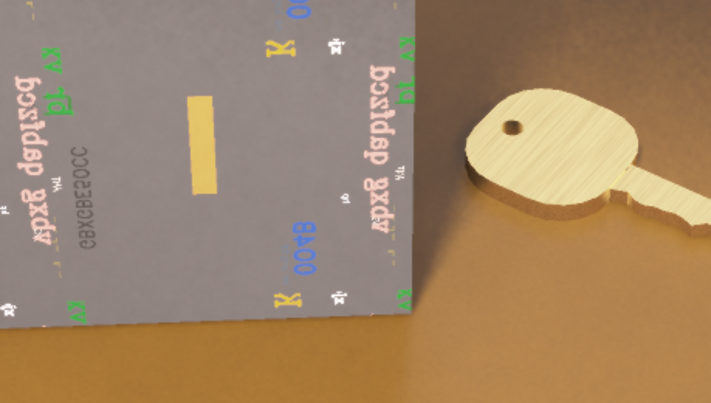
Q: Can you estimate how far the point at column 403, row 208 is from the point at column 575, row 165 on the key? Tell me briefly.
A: ~49 millimeters
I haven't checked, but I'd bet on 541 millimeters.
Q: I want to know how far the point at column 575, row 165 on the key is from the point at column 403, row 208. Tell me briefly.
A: Around 49 millimeters, point to point.
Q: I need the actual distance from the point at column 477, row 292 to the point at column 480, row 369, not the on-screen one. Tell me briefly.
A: roughly 17 millimeters
